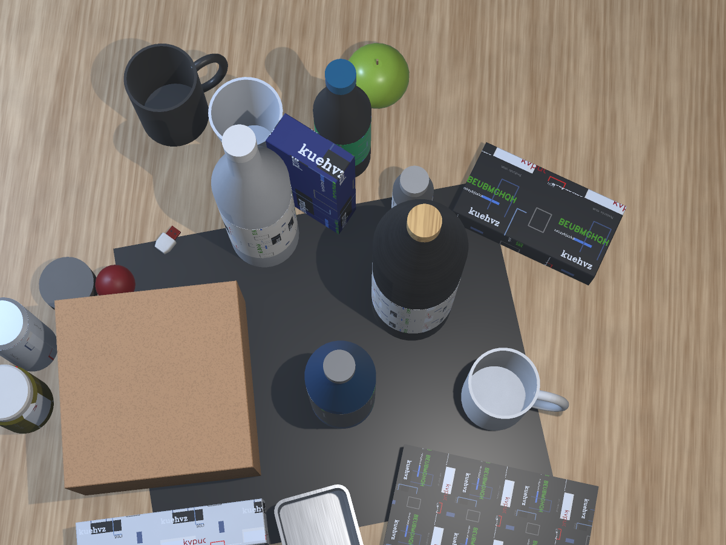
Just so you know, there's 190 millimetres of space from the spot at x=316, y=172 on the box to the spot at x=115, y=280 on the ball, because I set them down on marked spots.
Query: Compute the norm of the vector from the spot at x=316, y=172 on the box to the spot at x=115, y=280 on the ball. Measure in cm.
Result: 19
